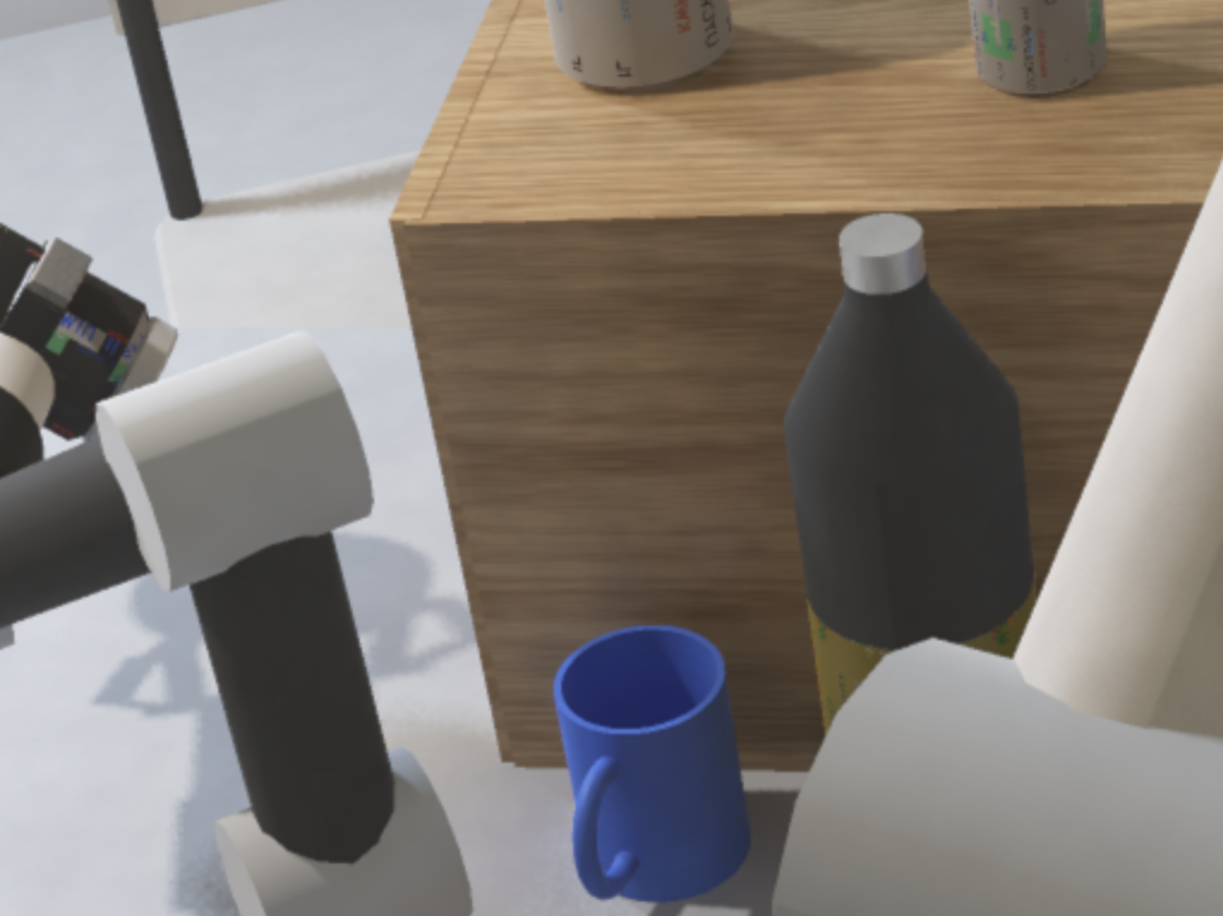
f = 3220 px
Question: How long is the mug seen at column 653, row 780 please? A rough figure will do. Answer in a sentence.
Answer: The true length of the mug seen at column 653, row 780, not its pixel size, is 11 cm.

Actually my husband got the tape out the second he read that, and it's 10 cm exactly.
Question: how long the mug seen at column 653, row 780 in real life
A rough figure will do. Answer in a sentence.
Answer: The overall length of the mug seen at column 653, row 780 works out to 10 cm.

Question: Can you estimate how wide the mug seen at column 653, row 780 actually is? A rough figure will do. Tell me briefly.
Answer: The mug seen at column 653, row 780 measures 6 cm across.

